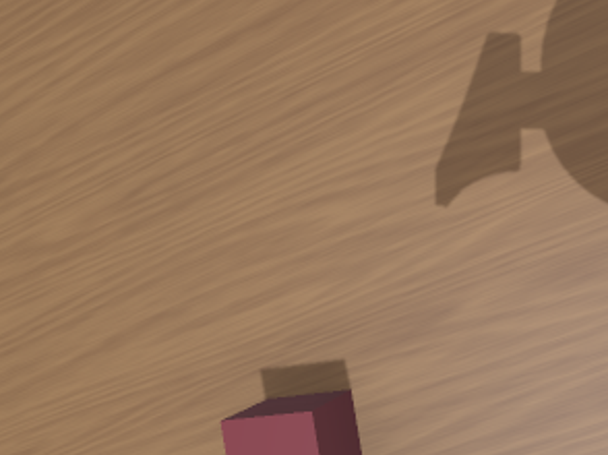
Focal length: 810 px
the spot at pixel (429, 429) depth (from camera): 11in
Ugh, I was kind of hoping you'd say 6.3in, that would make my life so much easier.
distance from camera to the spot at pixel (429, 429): 11in
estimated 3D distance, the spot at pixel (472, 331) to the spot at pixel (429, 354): 0.7in
